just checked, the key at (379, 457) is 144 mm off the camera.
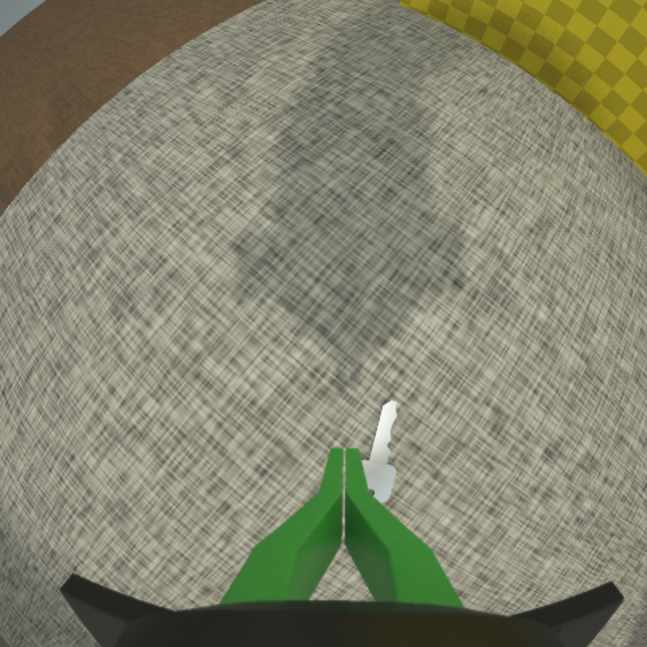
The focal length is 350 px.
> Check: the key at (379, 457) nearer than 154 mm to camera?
Yep.
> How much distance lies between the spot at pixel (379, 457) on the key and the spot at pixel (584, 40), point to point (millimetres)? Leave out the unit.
515
